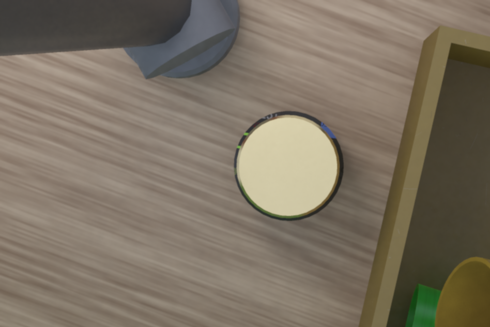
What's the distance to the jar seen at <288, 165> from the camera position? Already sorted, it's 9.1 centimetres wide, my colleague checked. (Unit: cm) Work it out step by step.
True size = 9.1 cm, as given
Opposite edges: (239, 190), (337, 141)
Apparent size = √((337 − 239)² + (190 − 141)²) = 110 px
Focal length ≈ 1290 px
Depth = focal length × true size ÷ apparent size = 1290 × 9.1 ÷ 110 = 106.7 cm
